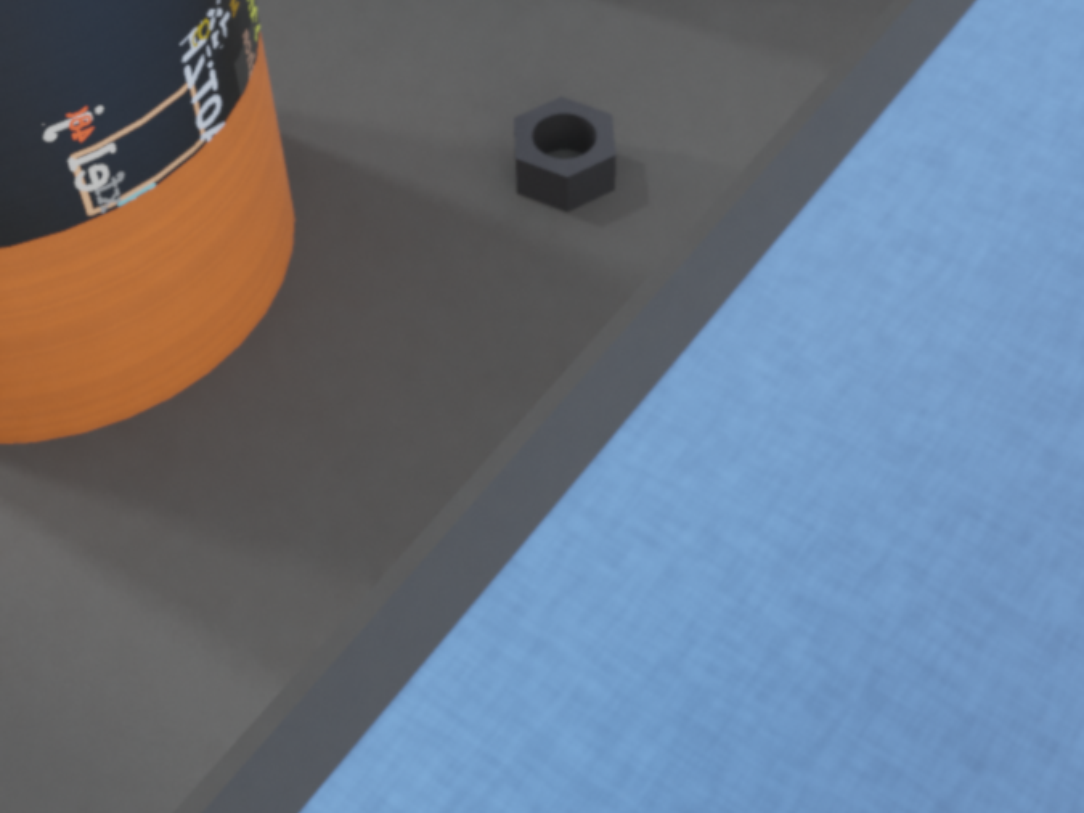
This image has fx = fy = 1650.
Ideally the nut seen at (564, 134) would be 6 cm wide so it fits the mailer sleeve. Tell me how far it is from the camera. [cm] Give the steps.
Physical span ≈ 1.6 cm
Endpoints: (516, 156), (616, 152)
Apparent span = √((616 - 516)² + (156 - 152)²) = 100 px
Distance from the camera = focal length × physical span / apparent span = 1650 × 1.6 / 100 = 26.4 cm
